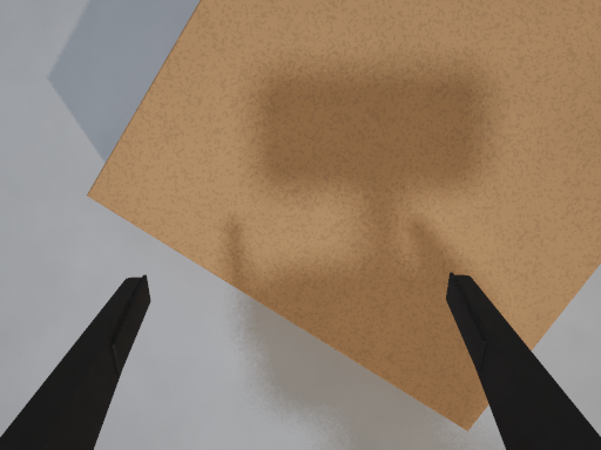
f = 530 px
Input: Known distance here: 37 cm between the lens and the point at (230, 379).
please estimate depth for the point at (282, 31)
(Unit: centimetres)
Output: 27.3 cm
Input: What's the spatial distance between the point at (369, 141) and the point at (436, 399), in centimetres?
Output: 15.8 cm
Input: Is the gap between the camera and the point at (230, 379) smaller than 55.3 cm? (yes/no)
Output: yes
